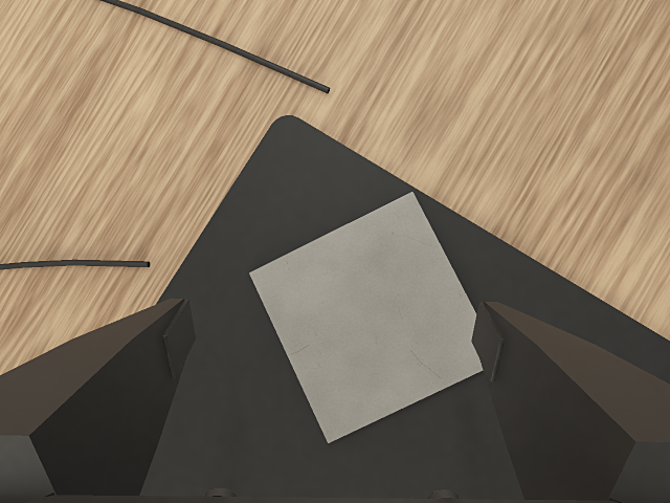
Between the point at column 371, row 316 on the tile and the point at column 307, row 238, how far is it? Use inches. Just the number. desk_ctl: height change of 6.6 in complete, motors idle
2
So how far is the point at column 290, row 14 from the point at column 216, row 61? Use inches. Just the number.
1.9
